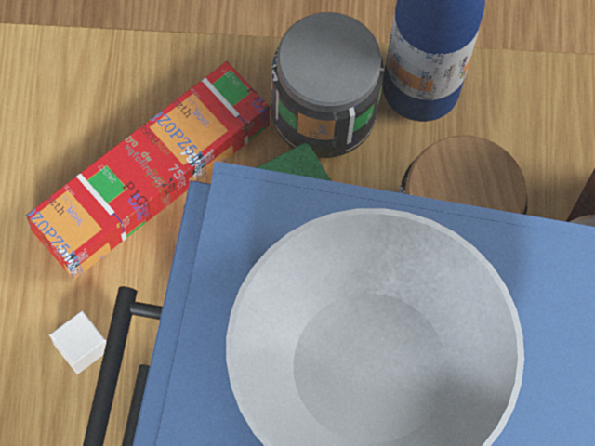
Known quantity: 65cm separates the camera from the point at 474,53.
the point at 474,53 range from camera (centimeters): 65
